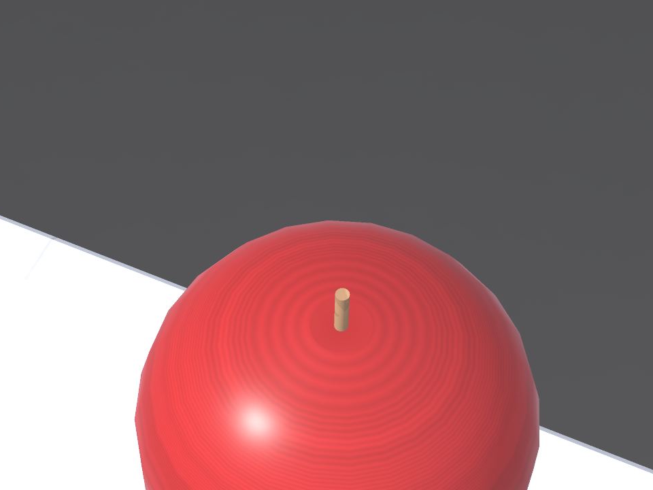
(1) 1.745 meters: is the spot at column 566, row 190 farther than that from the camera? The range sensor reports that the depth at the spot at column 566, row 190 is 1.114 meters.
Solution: no
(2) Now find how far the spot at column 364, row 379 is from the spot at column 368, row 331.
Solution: approximately 0.008 meters
